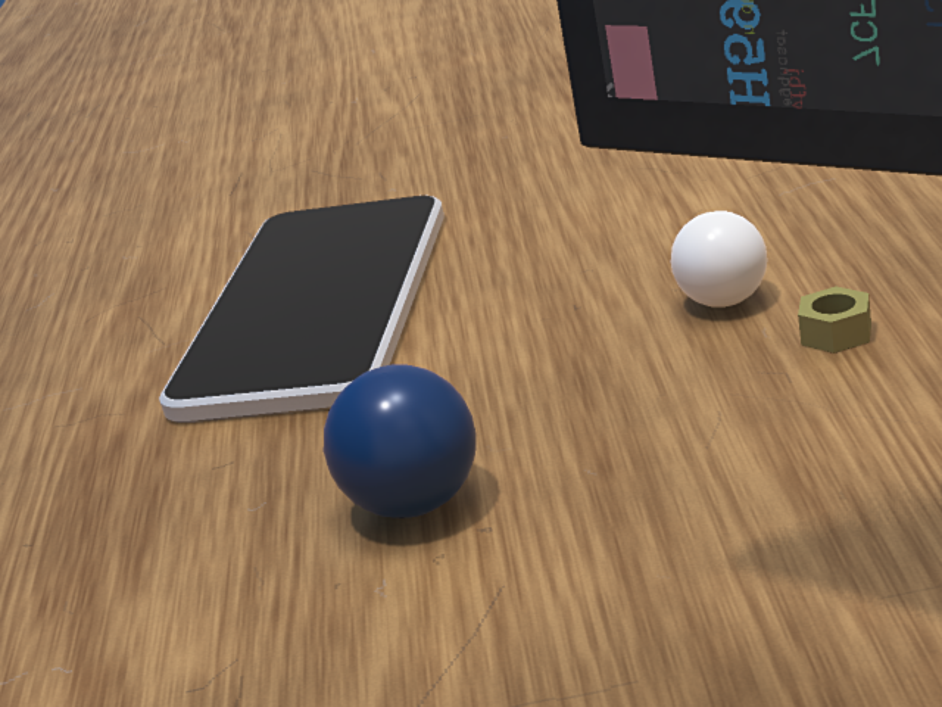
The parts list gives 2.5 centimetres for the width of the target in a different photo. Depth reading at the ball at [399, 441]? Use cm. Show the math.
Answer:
True size ≈ 3.9 cm
Edge pixels: (324, 441), (476, 441)
Size in pixels = 476 - 324 = 152 px
Focal length ≈ 1660 px
Depth = focal length · true size / size in pixels = 1660 · 3.9 / 152 = 42.6 cm
